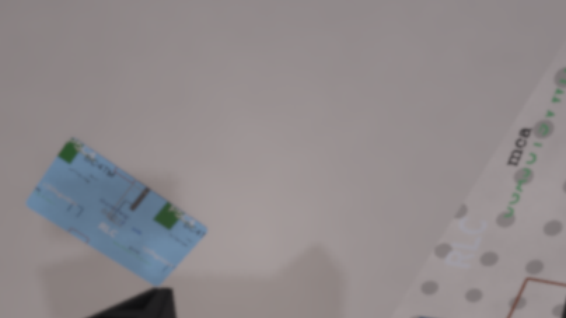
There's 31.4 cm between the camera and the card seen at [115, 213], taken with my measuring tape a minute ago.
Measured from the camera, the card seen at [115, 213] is 31.4 cm away.
